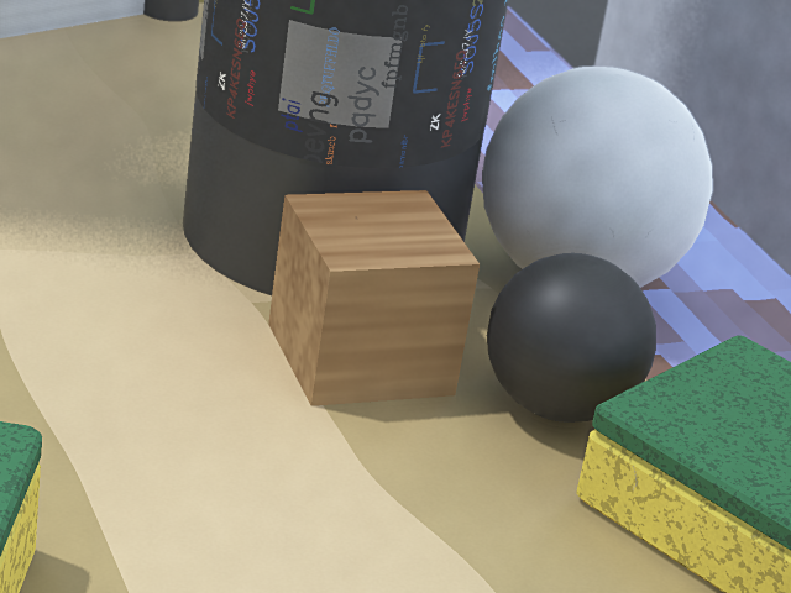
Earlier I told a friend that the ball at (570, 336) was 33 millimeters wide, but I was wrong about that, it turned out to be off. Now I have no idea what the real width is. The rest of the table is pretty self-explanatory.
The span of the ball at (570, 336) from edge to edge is 39 millimeters.
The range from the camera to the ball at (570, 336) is 435 millimeters.
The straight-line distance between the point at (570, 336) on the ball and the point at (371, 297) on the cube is 46 millimeters.
